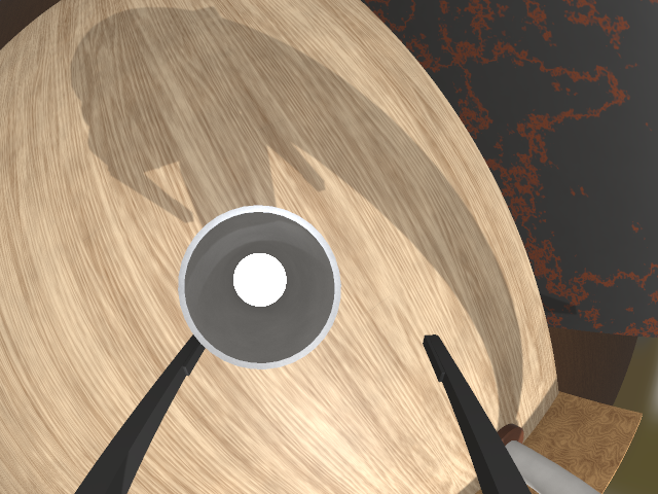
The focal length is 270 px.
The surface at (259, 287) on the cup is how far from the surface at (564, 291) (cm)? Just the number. 64.6
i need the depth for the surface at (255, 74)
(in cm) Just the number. 23.4
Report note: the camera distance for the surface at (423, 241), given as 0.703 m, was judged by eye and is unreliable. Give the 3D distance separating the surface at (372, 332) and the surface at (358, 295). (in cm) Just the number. 3.9
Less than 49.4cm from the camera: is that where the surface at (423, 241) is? yes
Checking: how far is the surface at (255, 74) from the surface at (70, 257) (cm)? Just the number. 26.6
